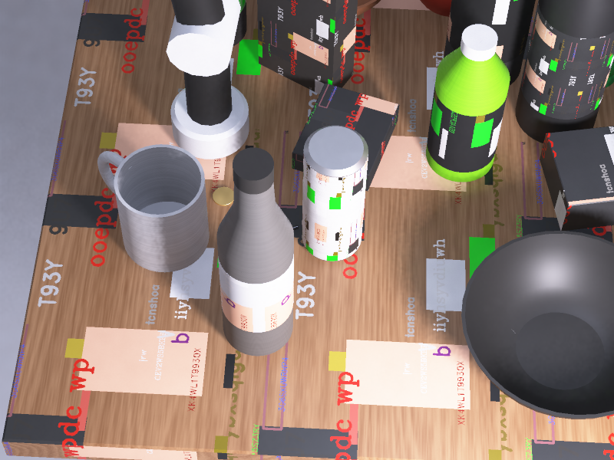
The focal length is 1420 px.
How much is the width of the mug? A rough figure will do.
0.07 m
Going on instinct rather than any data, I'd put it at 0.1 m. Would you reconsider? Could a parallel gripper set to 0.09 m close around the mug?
yes
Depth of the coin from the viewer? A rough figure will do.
1.29 m
